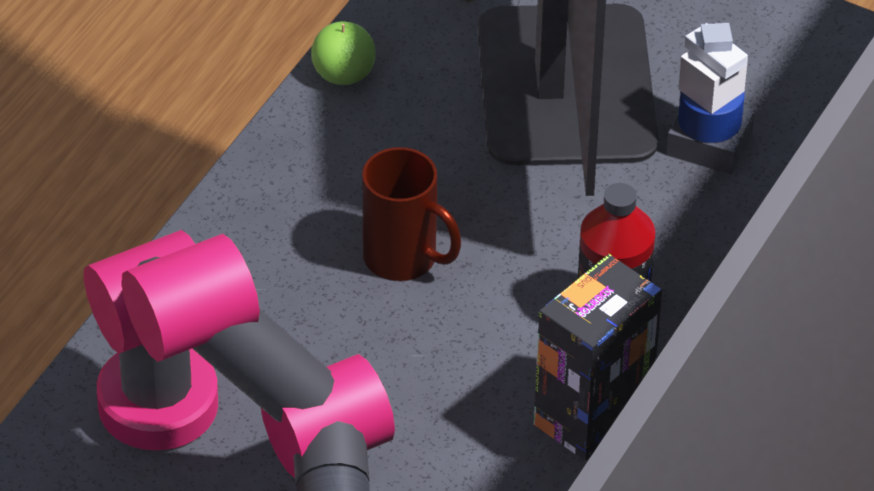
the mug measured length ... 0.13 m
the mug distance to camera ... 3.44 m
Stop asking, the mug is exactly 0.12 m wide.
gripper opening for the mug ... 0.12 m
